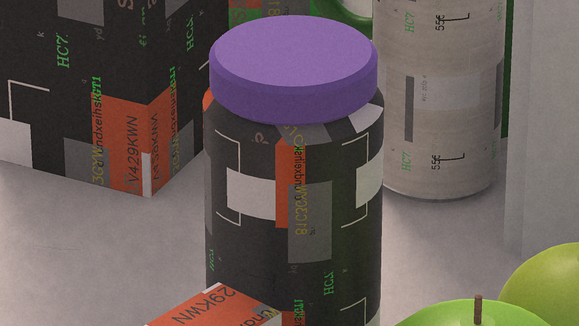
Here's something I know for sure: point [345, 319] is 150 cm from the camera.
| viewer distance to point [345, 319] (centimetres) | 150 |
